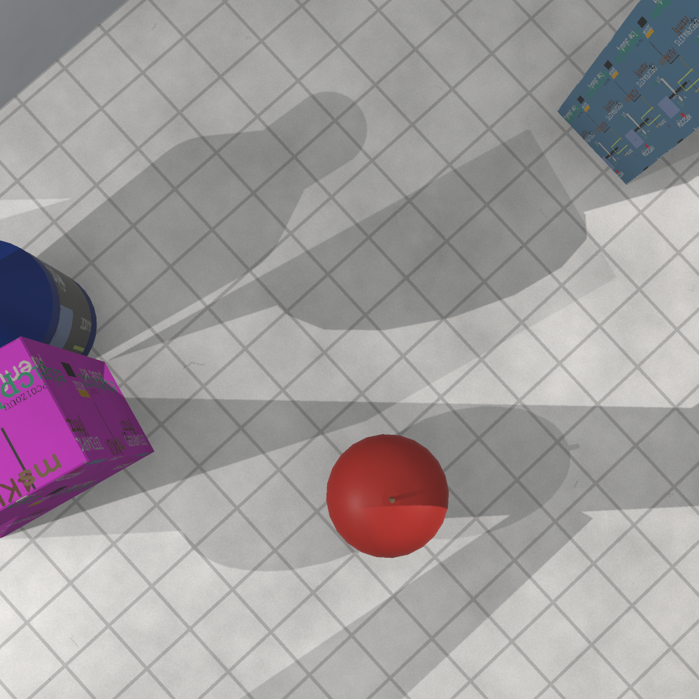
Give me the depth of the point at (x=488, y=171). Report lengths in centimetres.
roughly 60.8 cm
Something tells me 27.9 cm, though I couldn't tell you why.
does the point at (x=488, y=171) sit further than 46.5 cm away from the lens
yes
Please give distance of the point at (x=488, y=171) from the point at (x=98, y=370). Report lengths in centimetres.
roughly 25.7 cm
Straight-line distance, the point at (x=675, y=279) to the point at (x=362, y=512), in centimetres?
roughly 24 cm
